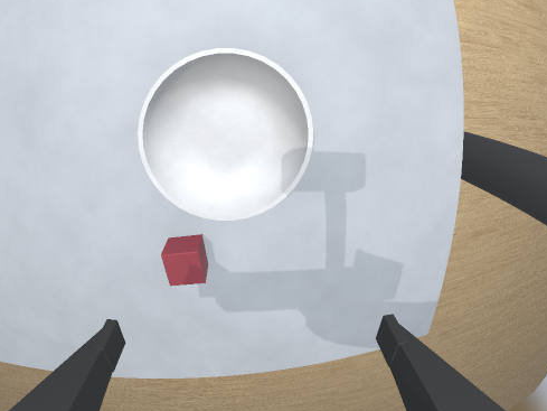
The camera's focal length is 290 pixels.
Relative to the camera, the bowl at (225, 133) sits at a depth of 18.4cm.
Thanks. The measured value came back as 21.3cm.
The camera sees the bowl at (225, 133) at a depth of 21.3cm.
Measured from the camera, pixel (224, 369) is 31.4cm away.
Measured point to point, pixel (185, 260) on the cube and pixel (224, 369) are 18.2cm apart.
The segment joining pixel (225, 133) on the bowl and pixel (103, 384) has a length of 18cm.
